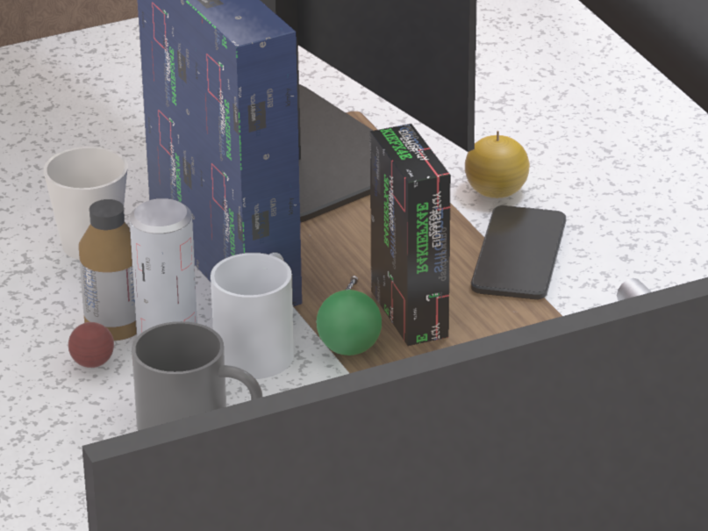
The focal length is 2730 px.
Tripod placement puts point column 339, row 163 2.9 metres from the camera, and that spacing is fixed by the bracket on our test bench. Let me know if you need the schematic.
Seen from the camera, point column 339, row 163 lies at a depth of 2.9 metres.
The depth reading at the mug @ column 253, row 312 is 2.55 metres.
